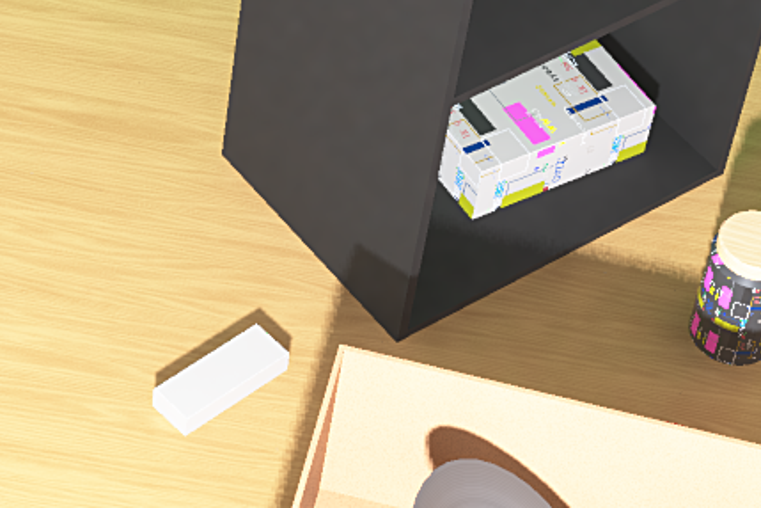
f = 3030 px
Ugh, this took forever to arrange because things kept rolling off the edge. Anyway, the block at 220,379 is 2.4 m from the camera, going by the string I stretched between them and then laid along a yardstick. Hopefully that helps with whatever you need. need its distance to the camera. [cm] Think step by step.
Distance from the camera ≈ 240.0 cm (from the question)
There's nothing to calculate: the depth is 240.0 cm.
